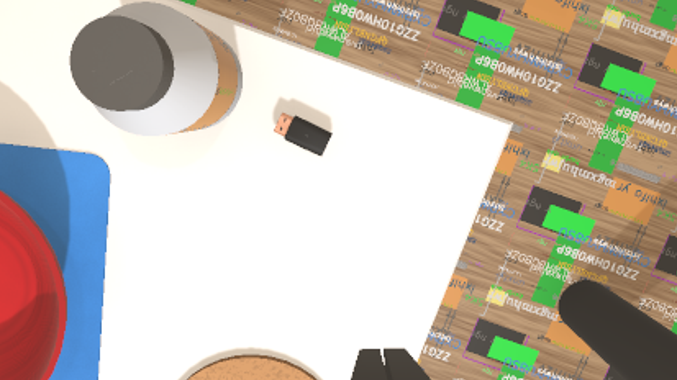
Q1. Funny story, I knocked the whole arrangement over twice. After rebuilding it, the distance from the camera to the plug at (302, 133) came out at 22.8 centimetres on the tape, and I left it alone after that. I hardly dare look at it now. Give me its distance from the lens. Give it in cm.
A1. 22.8

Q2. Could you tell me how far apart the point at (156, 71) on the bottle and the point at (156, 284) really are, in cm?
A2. 11.9

